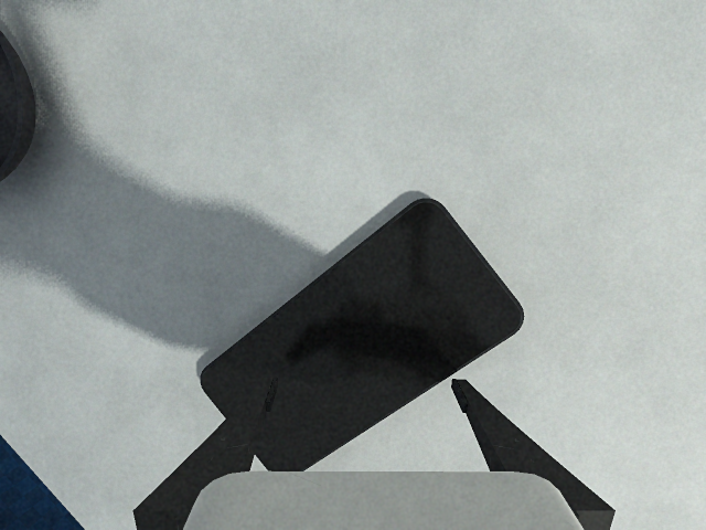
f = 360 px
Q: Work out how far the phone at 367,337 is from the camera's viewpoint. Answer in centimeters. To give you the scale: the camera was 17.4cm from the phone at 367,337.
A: 17.4
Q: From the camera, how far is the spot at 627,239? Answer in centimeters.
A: 15.7
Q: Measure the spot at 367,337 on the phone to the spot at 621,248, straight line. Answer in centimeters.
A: 11.9
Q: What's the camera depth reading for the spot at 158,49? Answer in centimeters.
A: 17.7
